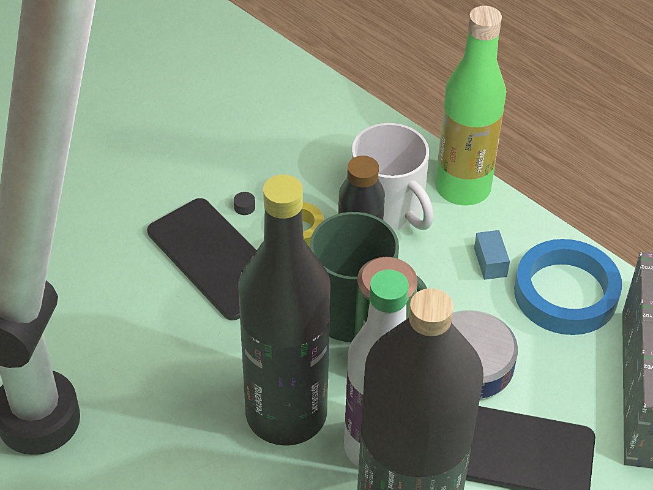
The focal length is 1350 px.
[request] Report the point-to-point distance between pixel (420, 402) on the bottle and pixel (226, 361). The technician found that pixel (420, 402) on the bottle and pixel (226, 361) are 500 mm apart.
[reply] Going straight from pixel (420, 402) on the bottle to pixel (226, 361) covers 500 mm.
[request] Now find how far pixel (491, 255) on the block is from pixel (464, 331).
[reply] Between pixel (491, 255) on the block and pixel (464, 331), the distance is 153 mm.
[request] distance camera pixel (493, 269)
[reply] The z-distance from the camera to pixel (493, 269) is 1869 mm.
